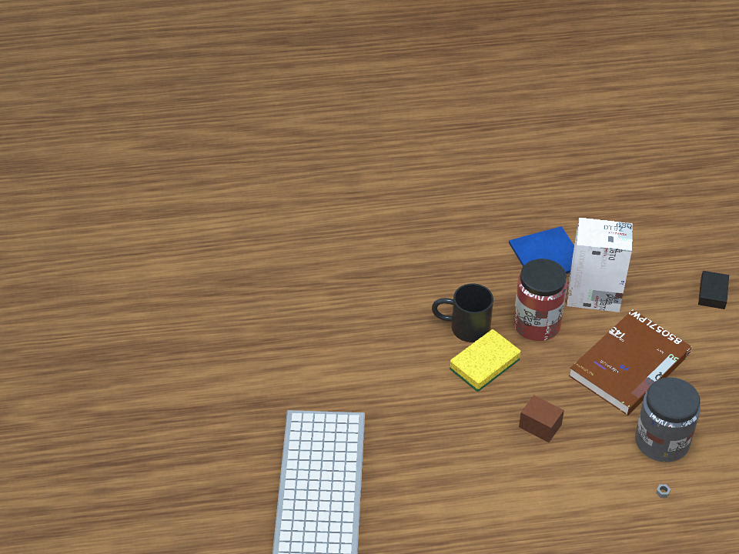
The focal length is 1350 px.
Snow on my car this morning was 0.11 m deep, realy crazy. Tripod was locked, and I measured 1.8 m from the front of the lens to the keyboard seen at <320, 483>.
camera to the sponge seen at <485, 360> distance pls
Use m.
It's 1.93 m away.

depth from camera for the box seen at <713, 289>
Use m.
2.03 m.

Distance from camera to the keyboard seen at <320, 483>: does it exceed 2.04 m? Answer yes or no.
no

